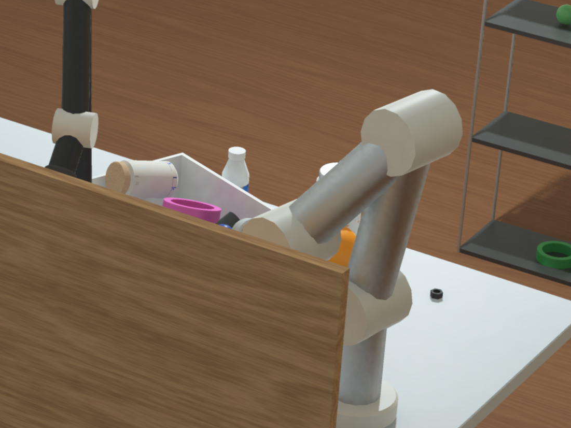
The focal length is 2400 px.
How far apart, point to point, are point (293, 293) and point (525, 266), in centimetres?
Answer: That's roughly 260 cm.
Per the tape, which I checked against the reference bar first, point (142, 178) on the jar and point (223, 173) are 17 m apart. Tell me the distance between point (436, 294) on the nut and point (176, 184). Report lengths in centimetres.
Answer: Around 49 cm.
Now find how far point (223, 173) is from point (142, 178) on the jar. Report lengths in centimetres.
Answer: That 17 m doesn't fit this picture. I'd estimate 17 cm.
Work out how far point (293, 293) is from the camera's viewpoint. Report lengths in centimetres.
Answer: Its depth is about 318 cm.
